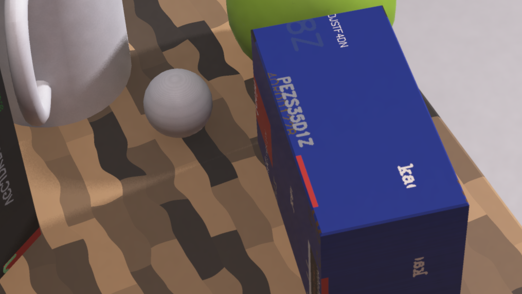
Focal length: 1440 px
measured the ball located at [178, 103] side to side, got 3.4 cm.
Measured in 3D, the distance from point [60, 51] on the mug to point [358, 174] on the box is 18.1 cm.
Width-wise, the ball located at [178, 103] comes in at 3.4 cm.
